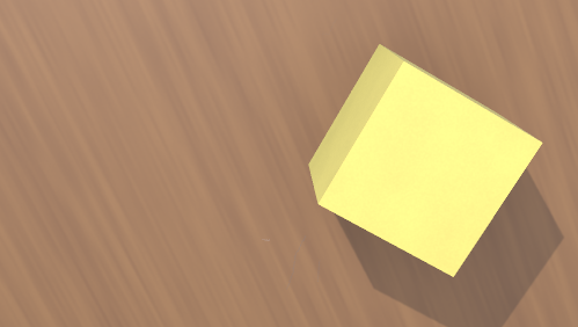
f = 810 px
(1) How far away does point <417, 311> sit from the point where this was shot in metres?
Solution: 0.307
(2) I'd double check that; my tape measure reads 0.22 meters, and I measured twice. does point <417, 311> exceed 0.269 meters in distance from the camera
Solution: No
